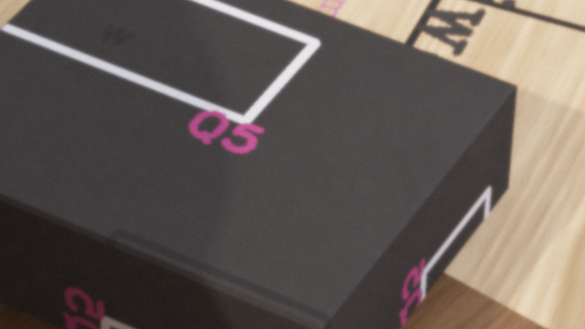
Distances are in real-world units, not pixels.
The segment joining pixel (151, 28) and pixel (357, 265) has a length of 7.2 cm.
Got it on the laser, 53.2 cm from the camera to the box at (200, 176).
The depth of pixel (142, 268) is 51.9 cm.
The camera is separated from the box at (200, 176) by 53.2 cm.
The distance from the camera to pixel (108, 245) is 52 cm.
